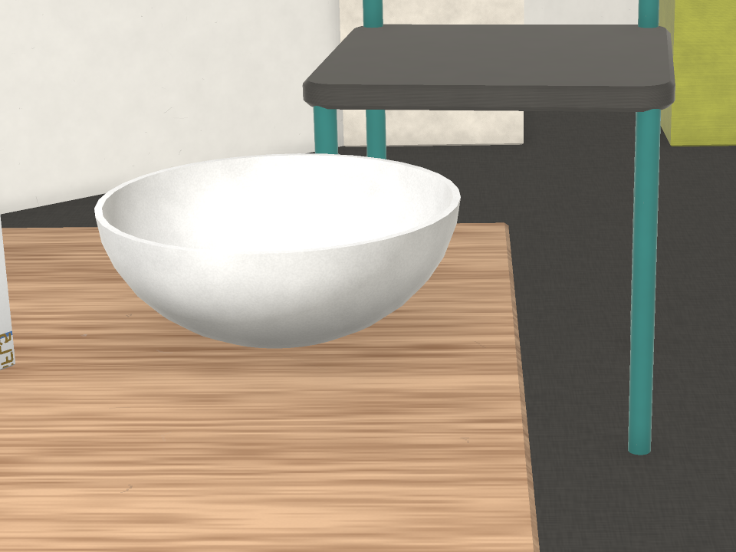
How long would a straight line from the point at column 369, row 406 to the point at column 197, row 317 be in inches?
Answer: 3.1
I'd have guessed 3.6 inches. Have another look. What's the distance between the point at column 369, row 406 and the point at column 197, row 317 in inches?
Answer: 3.1
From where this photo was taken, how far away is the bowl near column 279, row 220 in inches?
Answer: 28.7
